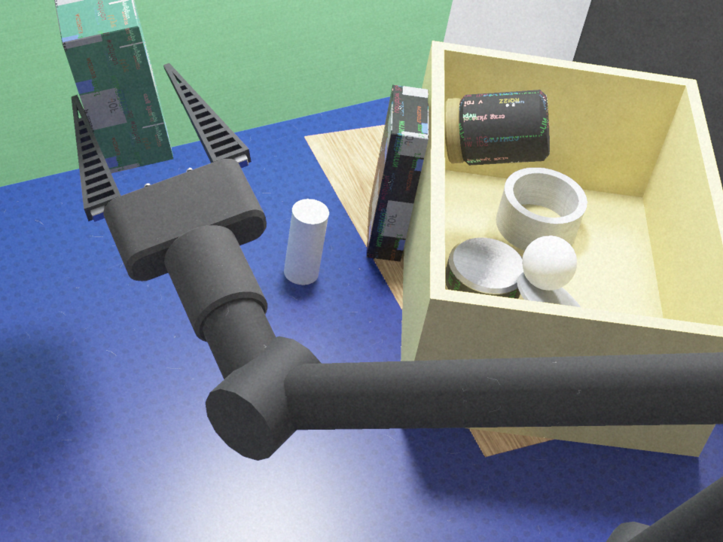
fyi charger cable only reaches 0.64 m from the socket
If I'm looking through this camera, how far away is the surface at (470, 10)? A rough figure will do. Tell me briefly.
Close to 3.51 m.
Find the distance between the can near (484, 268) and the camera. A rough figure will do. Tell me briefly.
Roughly 1.37 m.
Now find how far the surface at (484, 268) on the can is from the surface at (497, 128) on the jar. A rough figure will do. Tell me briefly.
The distance is about 0.16 m.
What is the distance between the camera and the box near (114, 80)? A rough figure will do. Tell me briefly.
Close to 1.04 m.
